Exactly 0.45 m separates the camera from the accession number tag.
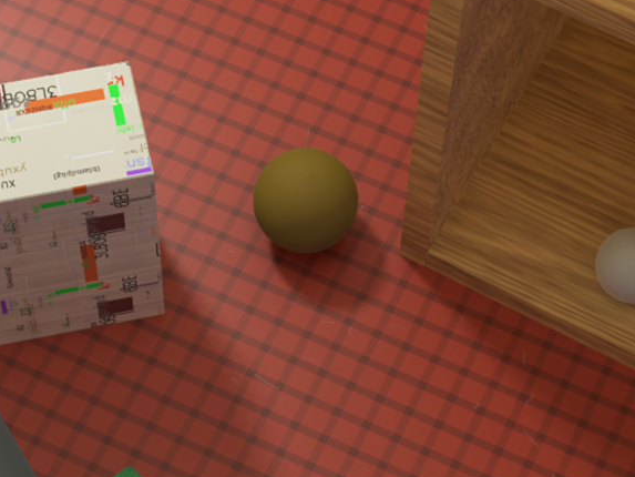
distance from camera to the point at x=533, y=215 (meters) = 1.21
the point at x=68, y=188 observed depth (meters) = 1.05
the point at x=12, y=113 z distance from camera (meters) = 1.07
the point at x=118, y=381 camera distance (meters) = 1.17
